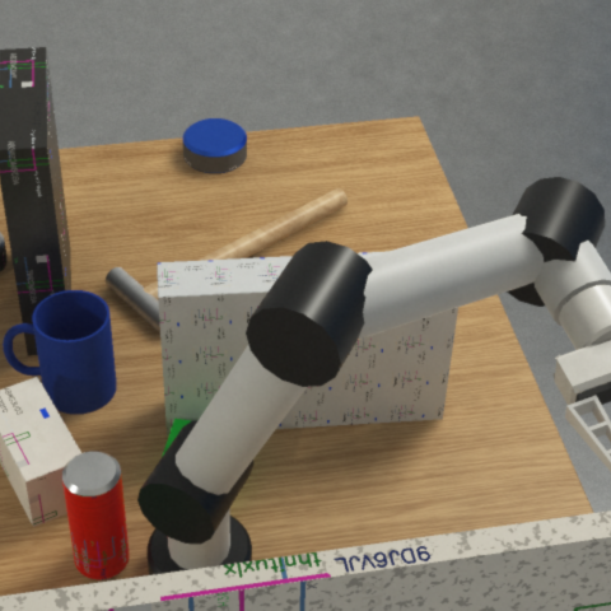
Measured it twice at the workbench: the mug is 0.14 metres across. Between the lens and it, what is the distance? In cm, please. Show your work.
Real size ≈ 14.0 cm (your figure)
Edges: (35, 310), (115, 390)
Size in the image = sqrt((115 - 35)^2 + (390 - 310)^2) = 113 px
Focal length ≈ 1350 px
Distance from the camera = focal length * real size / size in the image = 1350 * 14.0 / 113 = 167.3 cm
